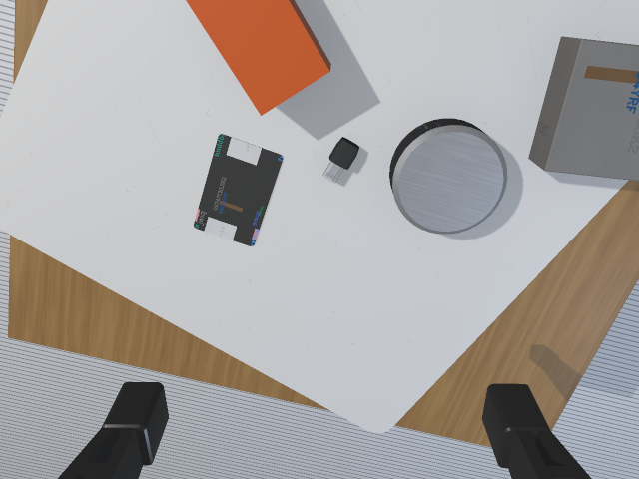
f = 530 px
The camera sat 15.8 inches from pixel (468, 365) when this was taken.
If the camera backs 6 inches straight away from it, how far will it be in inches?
21.8 inches.
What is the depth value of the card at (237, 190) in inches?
13.8 inches.
